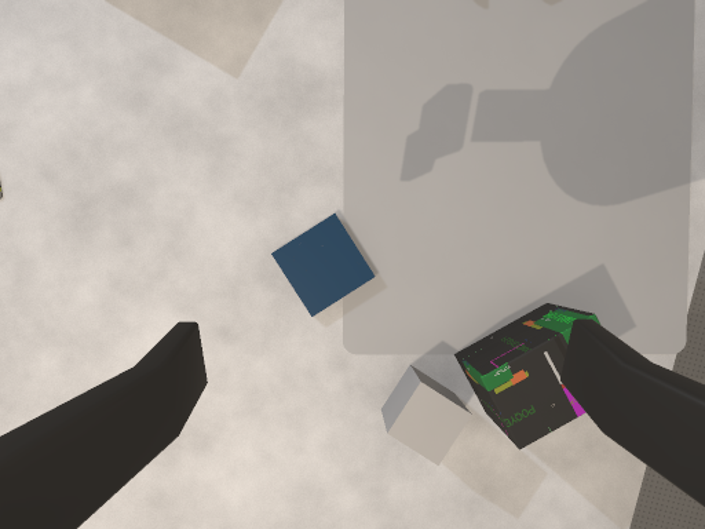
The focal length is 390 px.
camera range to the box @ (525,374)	8.4 inches
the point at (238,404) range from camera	10.3 inches
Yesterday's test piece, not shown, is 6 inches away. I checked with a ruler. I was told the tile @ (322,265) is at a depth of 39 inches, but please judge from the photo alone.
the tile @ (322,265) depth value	10 inches
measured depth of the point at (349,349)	10.3 inches
